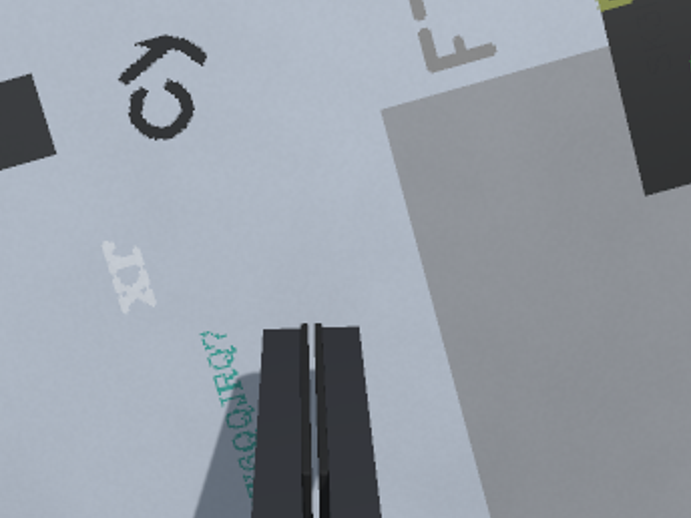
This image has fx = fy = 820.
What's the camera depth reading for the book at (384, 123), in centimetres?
11.6

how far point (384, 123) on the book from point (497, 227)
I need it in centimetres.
2.2

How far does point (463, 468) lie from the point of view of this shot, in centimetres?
12.4

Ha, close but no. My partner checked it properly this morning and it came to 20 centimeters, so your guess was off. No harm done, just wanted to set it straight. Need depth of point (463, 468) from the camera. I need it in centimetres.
20

